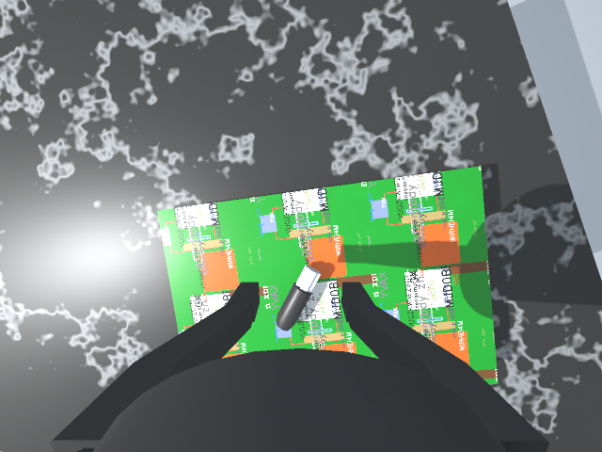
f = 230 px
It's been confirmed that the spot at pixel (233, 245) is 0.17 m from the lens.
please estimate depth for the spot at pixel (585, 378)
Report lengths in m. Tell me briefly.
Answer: The camera is 0.191 m from the spot at pixel (585, 378).
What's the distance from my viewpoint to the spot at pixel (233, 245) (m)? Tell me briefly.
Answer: 0.17 m, going by the figure you gave.
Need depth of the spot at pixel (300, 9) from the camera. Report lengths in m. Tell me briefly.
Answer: That's 0.18 m.
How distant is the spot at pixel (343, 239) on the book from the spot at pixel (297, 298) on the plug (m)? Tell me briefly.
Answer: Straight line: 0.052 m.
